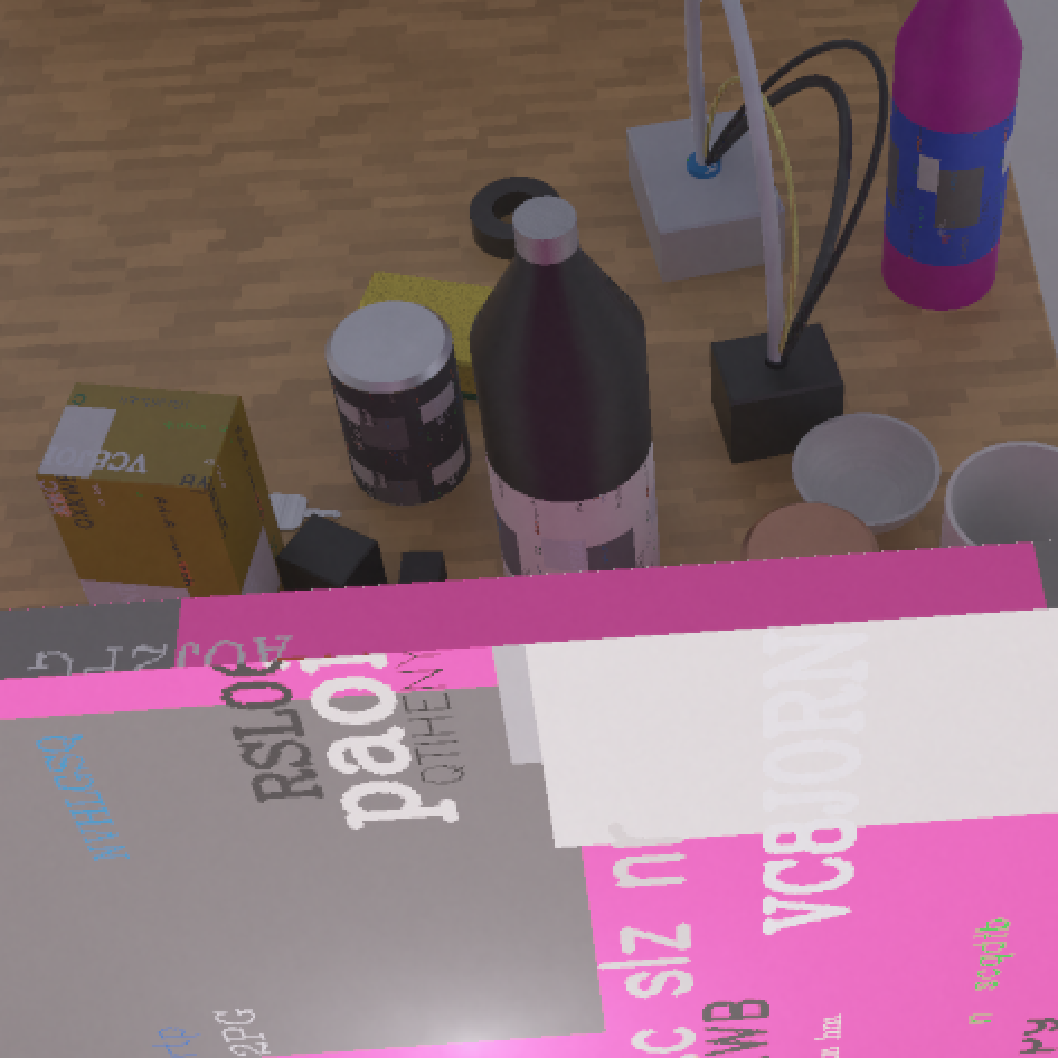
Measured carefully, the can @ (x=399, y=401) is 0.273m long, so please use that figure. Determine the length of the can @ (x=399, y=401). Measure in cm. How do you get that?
Physical span = 27.3 cm, as given
So the length is 27.3 cm.
